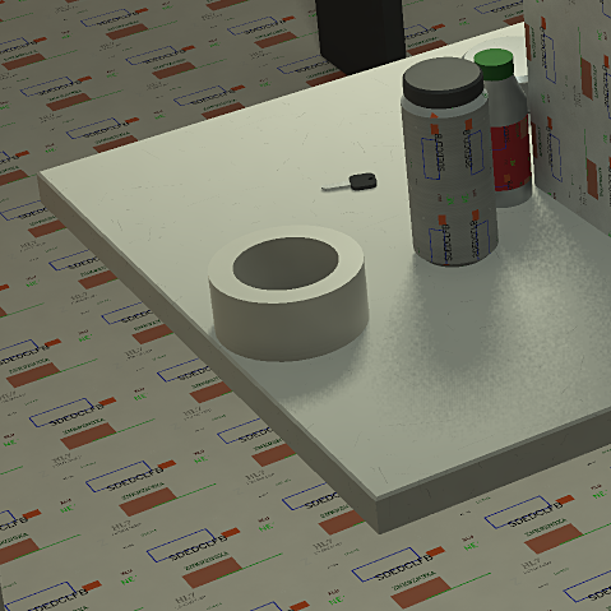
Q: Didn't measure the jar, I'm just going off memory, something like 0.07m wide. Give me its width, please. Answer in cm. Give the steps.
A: Distance from the camera ~ 214.9 cm
Edges: (406, 165), (491, 158)
Span in pixels = sqrt((491 - 406)**2 + (165 - 158)**2) = 85 px
Focal length ~ 2940 px
True span = distance from the camera * span in pixels / focal length = 214.9 * 85 / 2940 = 6.2 cm
